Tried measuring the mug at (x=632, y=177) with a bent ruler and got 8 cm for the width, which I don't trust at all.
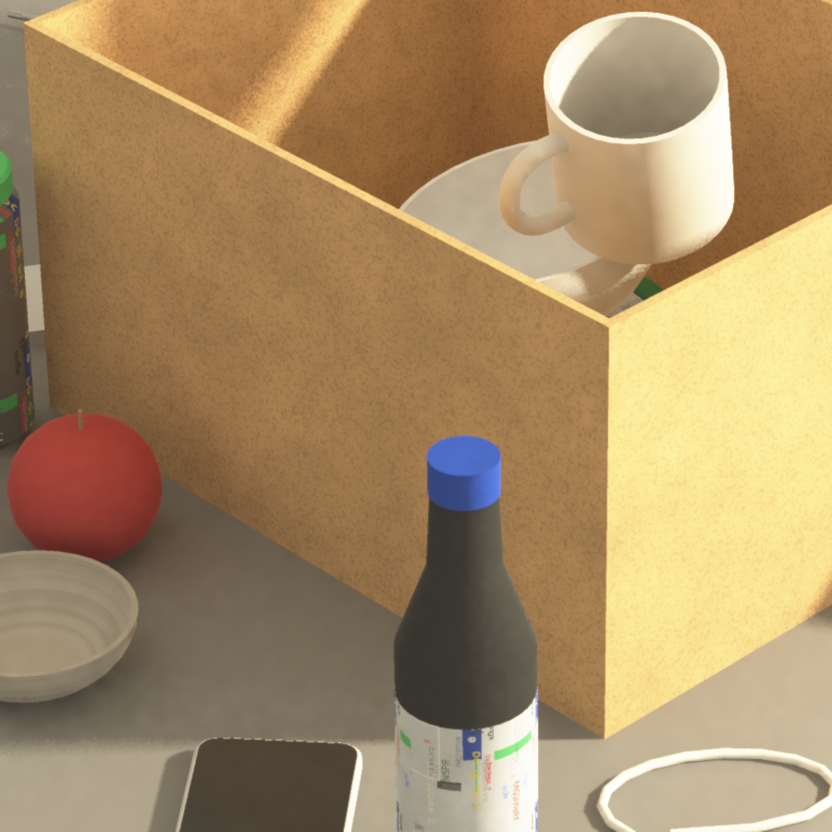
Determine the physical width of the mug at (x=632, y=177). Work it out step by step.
Distance ≈ 206.6 cm
Endpoints: (546, 109), (731, 165)
Span in pixels = √((731 - 546)² + (165 - 109)²) = 193 px
Focal length ≈ 4400 px
True span = distance × span in pixels / focal length = 206.6 × 193 / 4400 = 9.1 cm
